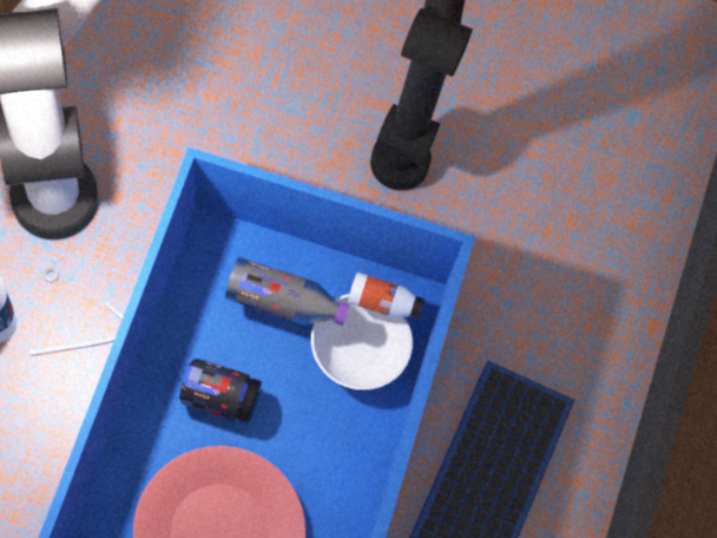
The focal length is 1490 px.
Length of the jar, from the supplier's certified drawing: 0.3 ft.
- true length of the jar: 0.3 ft
